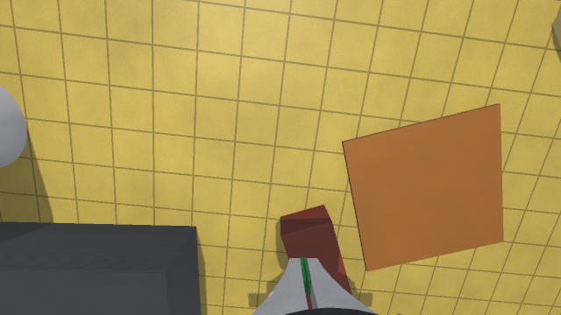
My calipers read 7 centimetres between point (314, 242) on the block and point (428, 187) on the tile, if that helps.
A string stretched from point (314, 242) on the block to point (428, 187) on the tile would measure 7 centimetres.
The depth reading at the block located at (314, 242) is 11 centimetres.
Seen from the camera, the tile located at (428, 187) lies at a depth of 13 centimetres.
